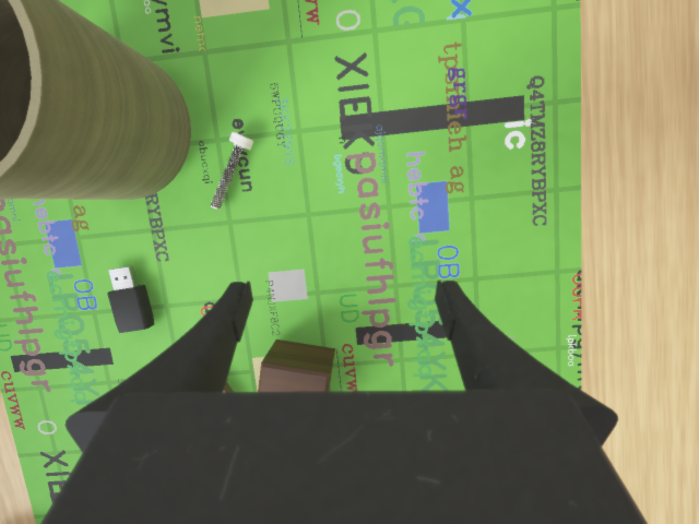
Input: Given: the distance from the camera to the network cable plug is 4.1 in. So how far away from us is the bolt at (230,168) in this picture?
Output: approximately 8 in
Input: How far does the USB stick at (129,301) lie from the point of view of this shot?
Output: approximately 8 in
